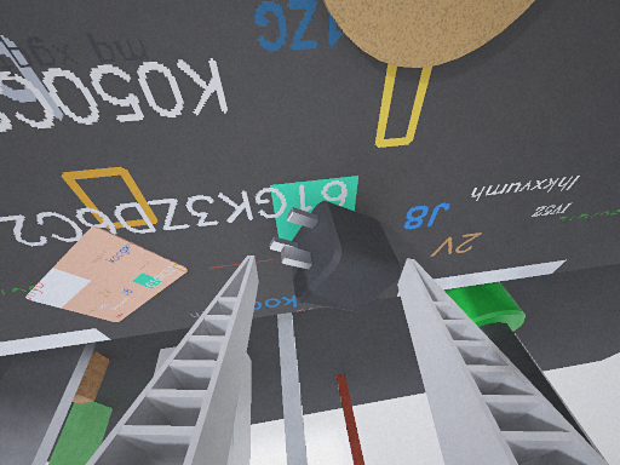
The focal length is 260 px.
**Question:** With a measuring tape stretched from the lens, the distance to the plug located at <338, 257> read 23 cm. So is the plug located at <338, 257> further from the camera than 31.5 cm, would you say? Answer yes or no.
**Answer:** No.

